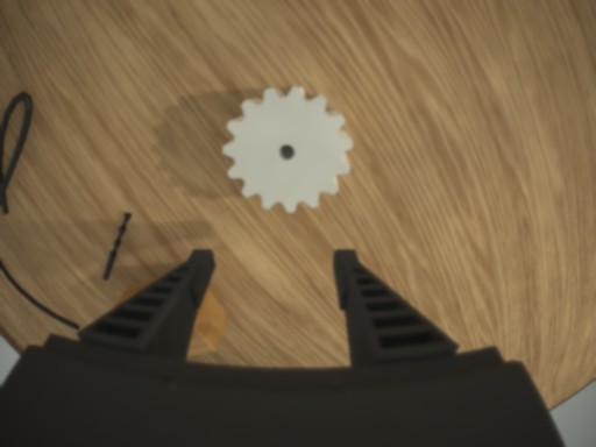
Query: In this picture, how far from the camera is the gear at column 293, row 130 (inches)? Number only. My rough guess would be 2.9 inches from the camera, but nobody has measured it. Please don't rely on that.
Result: 4
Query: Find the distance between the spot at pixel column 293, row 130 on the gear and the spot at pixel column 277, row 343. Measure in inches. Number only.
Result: 5.7
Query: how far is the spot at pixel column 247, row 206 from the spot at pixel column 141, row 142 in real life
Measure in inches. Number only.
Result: 2.6
